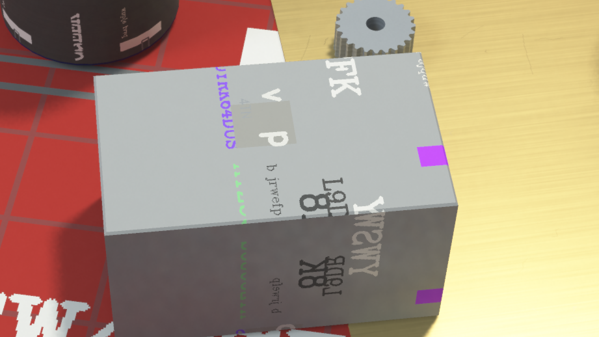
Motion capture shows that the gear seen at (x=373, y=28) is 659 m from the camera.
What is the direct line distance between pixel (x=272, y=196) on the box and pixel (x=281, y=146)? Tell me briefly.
About 22 mm.
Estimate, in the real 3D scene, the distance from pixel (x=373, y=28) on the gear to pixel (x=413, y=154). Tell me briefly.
Roughly 129 mm.
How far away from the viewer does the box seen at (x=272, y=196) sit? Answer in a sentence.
The camera is 528 mm from the box seen at (x=272, y=196).
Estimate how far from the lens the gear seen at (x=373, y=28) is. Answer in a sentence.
That 659 m doesn't fit this picture. I'd estimate 659 mm.
